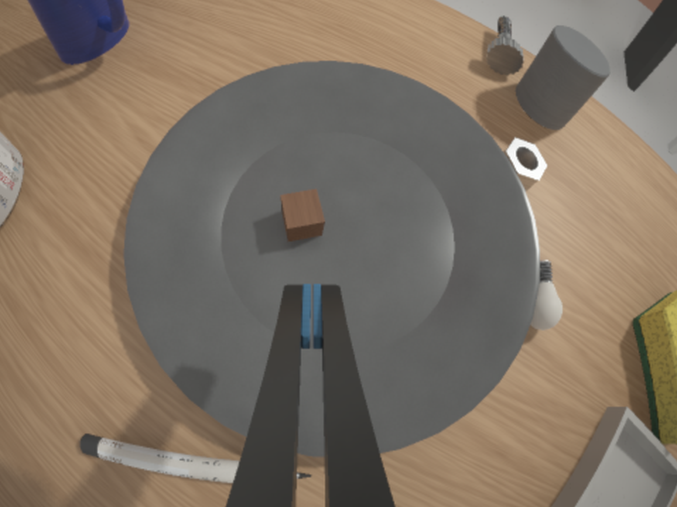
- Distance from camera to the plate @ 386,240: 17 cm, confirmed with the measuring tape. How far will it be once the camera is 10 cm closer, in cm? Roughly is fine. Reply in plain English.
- It works out to 7 cm.
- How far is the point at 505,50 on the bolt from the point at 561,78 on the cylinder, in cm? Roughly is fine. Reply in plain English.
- It comes to 5 cm.
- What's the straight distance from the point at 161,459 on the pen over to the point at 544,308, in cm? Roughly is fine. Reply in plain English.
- 18 cm
